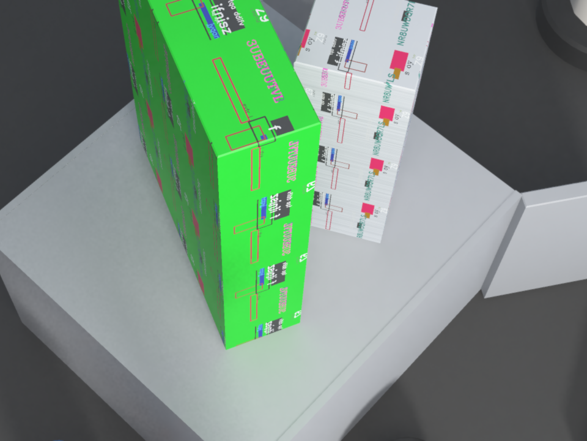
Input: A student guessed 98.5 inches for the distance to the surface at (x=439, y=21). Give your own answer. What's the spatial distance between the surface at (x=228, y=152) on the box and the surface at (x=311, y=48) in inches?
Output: 5.7 inches
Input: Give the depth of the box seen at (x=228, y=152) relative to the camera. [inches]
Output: 23.1 inches
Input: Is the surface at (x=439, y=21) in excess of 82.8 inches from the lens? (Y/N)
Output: N
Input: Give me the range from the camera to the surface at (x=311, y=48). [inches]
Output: 27.7 inches
